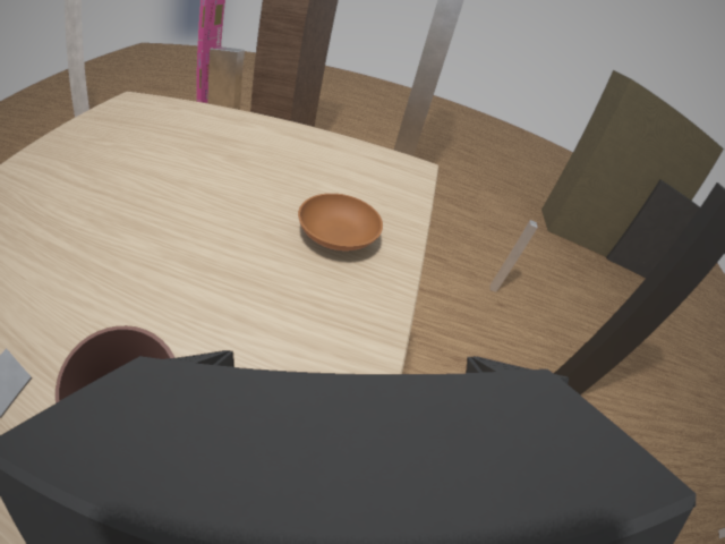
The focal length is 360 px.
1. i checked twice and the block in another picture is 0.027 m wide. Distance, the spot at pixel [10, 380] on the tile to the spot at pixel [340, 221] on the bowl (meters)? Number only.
0.441
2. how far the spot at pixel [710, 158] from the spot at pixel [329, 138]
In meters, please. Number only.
2.519
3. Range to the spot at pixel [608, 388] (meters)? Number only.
1.366
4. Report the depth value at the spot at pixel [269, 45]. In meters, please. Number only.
1.273
